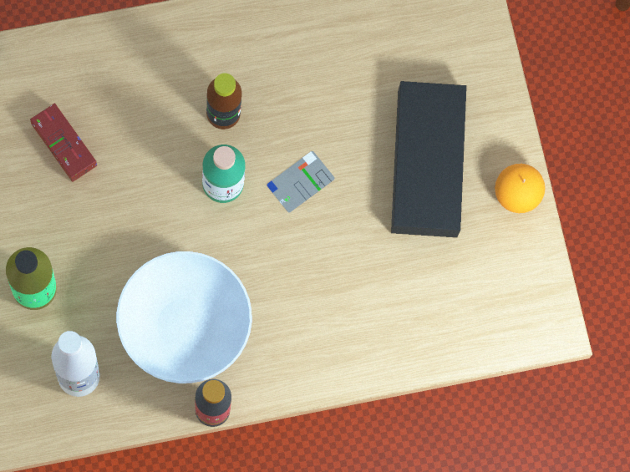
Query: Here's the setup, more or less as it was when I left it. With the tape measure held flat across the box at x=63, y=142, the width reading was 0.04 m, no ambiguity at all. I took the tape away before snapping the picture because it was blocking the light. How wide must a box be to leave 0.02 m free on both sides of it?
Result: 0.08 m.
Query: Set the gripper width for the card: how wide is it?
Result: 0.05 m.
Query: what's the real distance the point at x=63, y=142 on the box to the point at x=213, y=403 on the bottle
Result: 0.42 m.
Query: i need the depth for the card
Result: 2.82 m.
